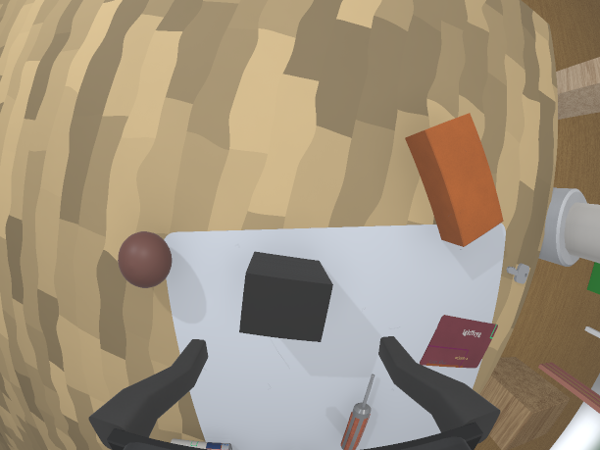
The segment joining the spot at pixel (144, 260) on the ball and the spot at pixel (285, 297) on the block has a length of 92 mm.
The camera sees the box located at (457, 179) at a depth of 166 mm.
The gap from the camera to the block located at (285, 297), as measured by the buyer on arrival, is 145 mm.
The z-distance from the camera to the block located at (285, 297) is 145 mm.
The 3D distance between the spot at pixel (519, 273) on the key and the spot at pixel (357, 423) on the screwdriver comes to 217 mm.
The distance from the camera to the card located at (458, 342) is 219 mm.
